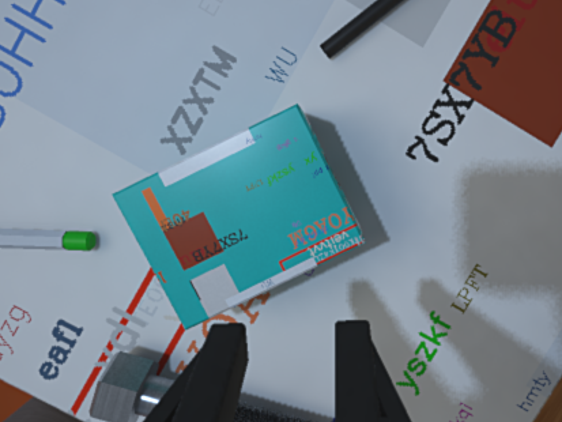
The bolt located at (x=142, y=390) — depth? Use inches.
I'd estimate 8.2 inches.

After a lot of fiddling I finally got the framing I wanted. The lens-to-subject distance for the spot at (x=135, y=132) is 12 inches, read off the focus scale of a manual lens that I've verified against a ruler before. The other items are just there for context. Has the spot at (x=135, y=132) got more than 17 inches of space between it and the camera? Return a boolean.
false

